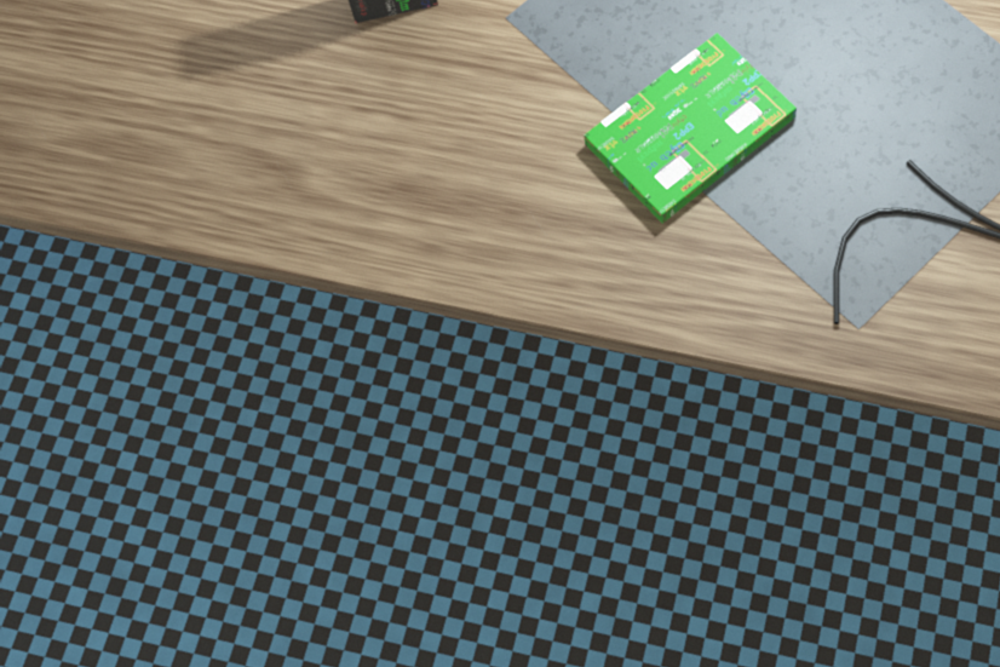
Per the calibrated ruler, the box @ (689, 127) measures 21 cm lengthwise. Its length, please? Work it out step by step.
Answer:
Actual span = 21.0 cm (given)
No estimate is needed, so the answer is 21.0 cm.
